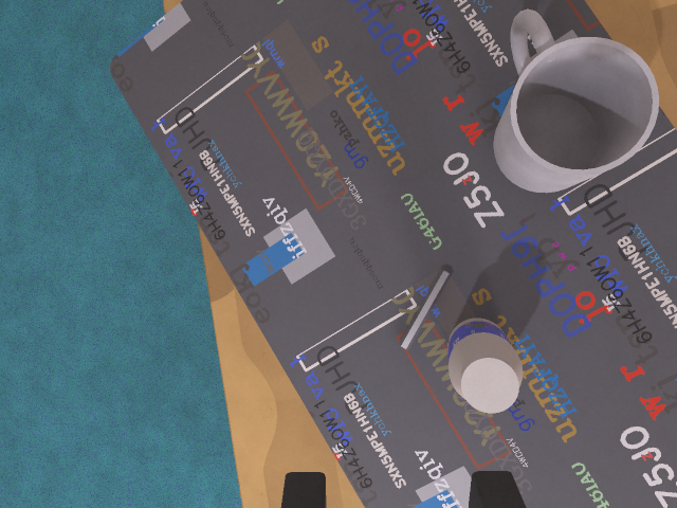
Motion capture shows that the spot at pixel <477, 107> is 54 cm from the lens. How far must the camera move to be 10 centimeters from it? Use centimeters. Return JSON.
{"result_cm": 44}

